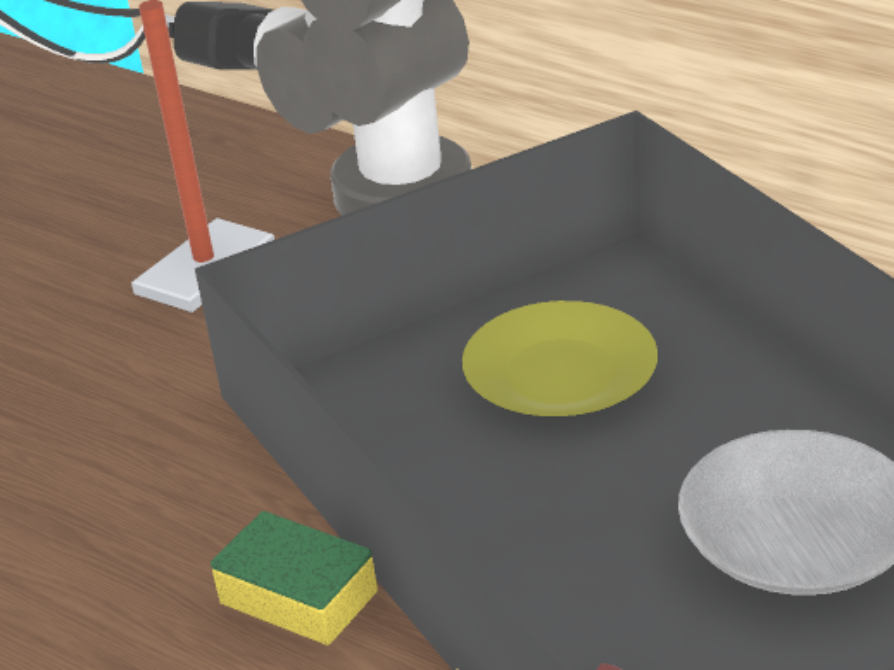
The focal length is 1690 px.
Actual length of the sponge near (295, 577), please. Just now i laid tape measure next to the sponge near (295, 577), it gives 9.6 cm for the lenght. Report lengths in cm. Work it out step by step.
True size = 9.6 cm (as stated)
No estimate is needed, so the answer is 9.6 cm.
